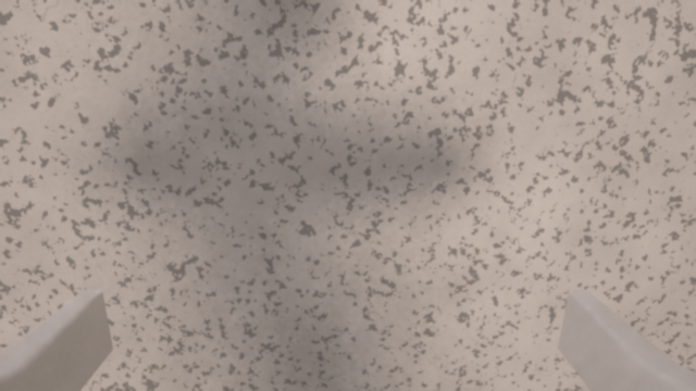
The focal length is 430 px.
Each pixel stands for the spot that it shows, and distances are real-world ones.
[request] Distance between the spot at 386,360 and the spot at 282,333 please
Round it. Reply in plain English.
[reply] Going straight from the spot at 386,360 to the spot at 282,333 covers 0.05 m.
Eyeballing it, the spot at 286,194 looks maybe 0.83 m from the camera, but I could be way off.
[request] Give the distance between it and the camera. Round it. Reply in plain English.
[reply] Along the camera's viewing axis, the spot at 286,194 is 0.17 m out.
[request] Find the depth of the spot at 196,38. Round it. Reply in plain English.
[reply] The scene depth at the spot at 196,38 is 0.15 m.
